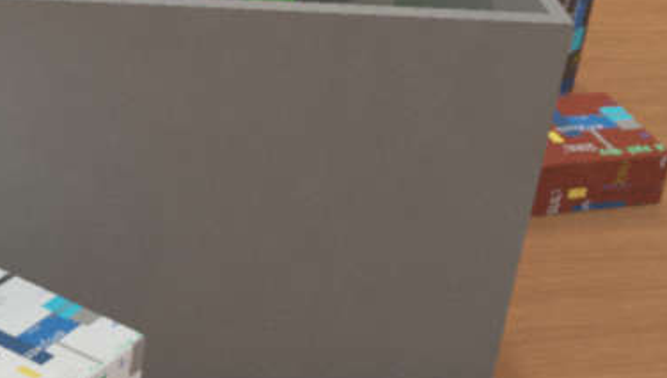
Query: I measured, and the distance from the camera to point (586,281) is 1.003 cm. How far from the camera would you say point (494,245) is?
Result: ~0.875 metres
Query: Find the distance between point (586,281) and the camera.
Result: I think there's been a mix-up: it looks like 1.003 metres, not 1.003 cm.
